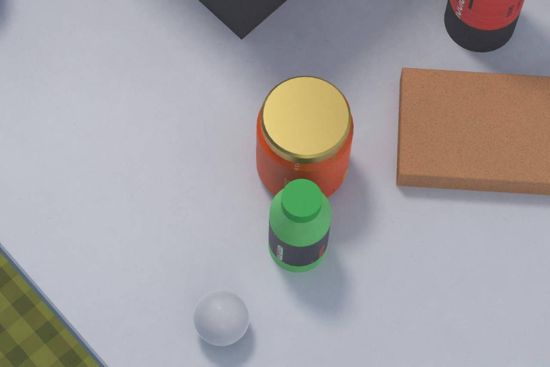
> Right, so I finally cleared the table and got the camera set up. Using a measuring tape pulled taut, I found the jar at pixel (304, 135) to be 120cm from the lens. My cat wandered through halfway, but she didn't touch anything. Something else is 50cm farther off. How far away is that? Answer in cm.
170cm
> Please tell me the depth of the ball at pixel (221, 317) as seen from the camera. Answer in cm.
120cm
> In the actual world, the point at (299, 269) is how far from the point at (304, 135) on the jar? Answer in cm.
11.5cm
